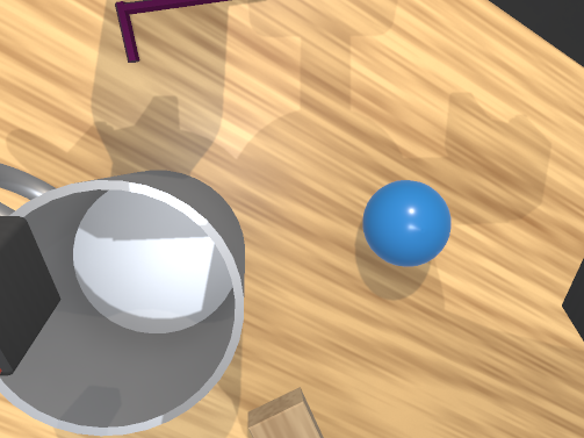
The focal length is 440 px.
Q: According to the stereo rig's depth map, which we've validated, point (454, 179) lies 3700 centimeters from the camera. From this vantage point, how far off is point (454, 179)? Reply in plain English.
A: Roughly 23.7 centimeters. The 3700 centimeters figure must have the wrong number or unit.
